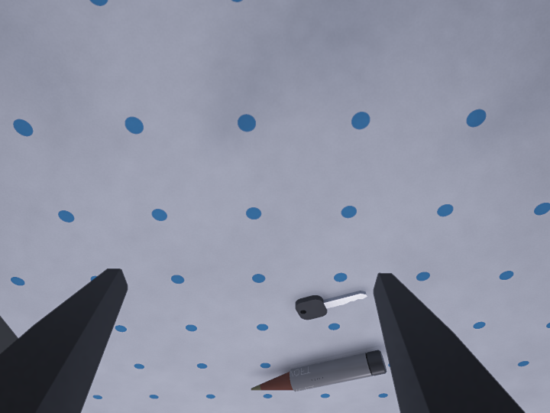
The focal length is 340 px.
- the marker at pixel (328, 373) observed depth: 247 mm
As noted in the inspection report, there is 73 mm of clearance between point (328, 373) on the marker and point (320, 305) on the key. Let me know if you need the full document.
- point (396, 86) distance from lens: 150 mm
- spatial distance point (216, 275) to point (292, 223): 65 mm
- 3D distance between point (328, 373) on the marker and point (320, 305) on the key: 73 mm
